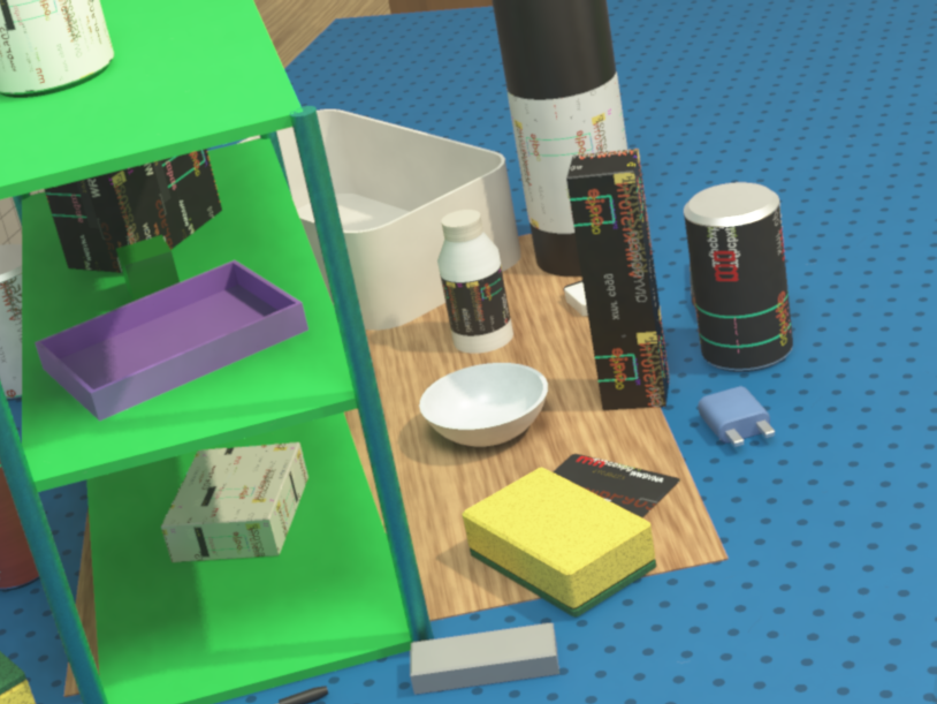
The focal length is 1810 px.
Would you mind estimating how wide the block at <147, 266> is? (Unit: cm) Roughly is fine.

3 cm

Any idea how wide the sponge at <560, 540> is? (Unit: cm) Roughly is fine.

7 cm

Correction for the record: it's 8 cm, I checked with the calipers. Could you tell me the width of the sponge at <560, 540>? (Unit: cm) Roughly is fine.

8 cm

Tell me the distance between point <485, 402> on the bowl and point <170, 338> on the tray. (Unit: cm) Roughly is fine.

31 cm

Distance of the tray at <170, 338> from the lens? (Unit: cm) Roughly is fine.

118 cm

